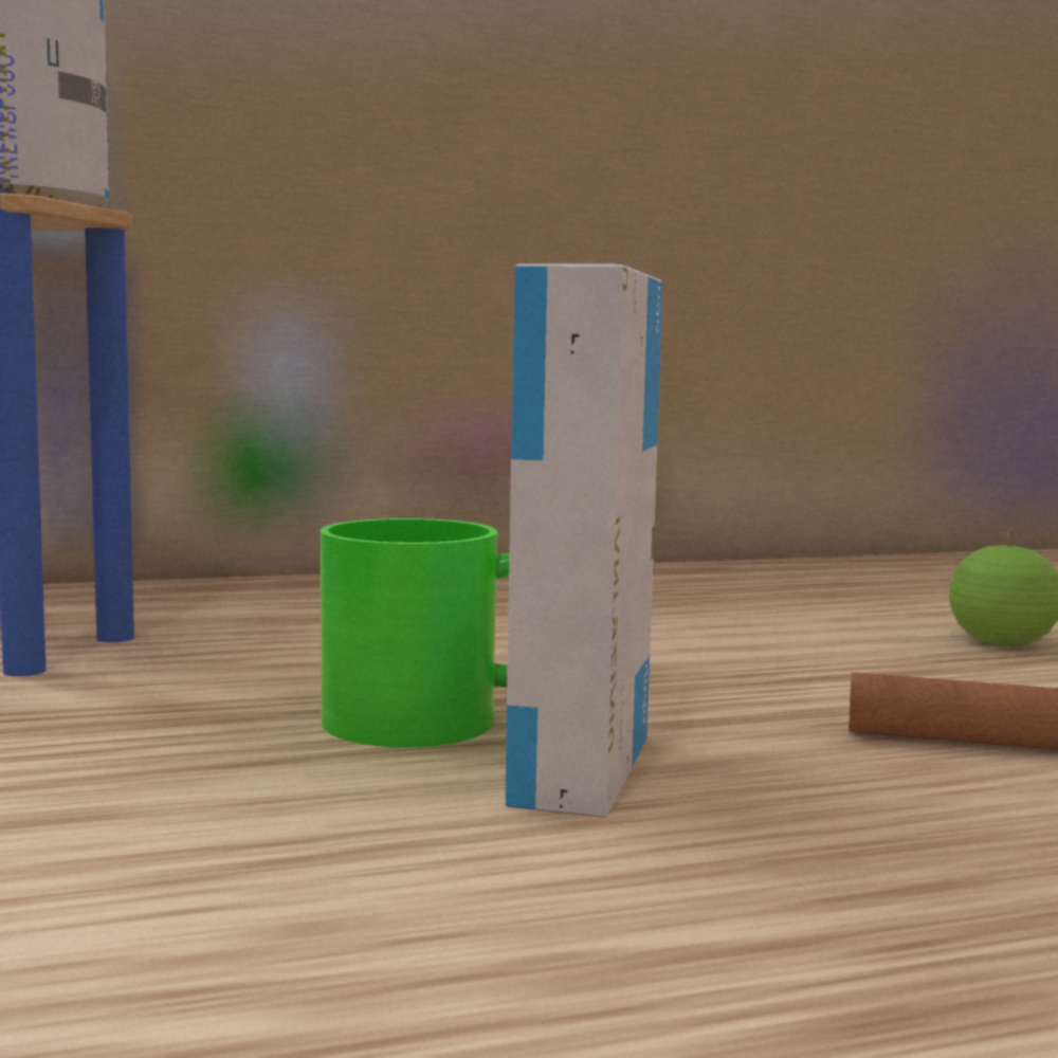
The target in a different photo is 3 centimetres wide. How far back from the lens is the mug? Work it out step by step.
True size ≈ 7.1 cm
Edge pixels: (321, 633), (494, 633)
Size in pixels = 494 - 321 = 173 px
Focal length ≈ 1270 px
Depth = focal length * true size / size in pixels = 1270 * 7.1 / 173 = 52.1 cm
